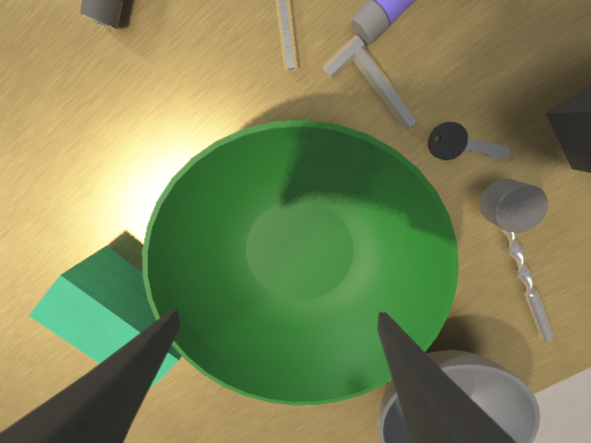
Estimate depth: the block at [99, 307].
Approx. 196 mm
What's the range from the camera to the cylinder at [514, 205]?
Approx. 194 mm
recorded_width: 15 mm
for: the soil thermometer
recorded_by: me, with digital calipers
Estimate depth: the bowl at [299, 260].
Approx. 228 mm
